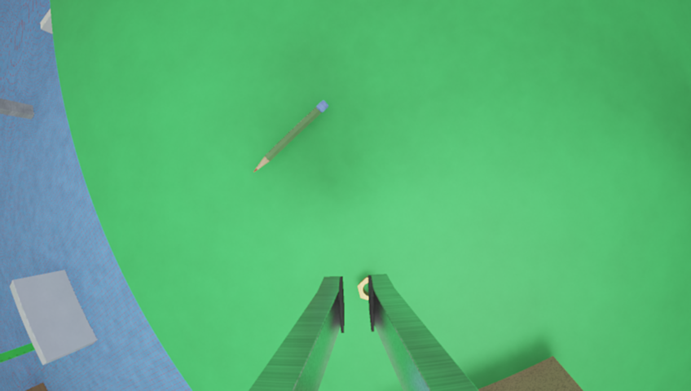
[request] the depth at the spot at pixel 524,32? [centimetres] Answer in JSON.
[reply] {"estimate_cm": 26.2}
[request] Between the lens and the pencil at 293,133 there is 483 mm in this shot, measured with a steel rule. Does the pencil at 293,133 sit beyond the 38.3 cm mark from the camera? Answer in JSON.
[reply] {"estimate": true}
